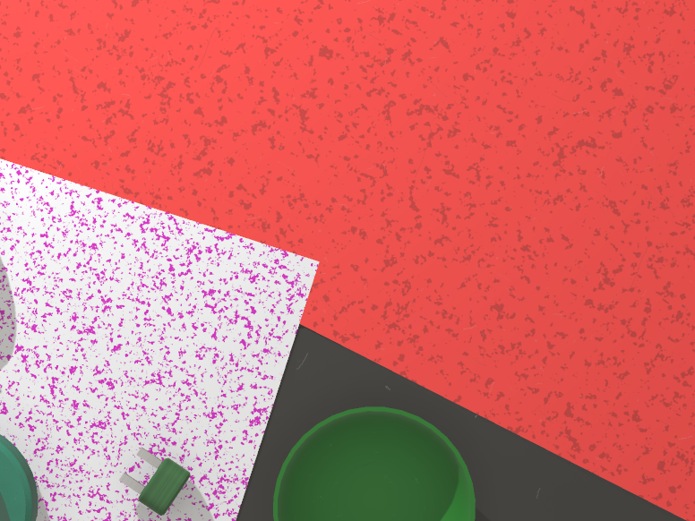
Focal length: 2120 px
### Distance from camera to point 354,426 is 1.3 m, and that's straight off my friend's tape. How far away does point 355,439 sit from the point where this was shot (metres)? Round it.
1.3

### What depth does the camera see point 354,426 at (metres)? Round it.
1.3

